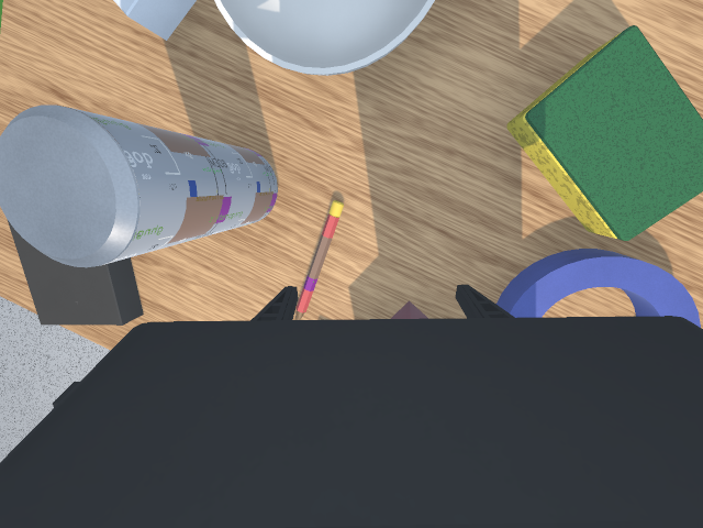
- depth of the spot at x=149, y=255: 255 millimetres
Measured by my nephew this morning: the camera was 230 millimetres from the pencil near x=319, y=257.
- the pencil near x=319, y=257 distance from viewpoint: 230 millimetres
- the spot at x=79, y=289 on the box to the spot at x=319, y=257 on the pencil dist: 193 millimetres
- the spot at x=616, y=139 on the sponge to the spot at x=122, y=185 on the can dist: 222 millimetres
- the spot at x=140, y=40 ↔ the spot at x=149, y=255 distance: 155 millimetres
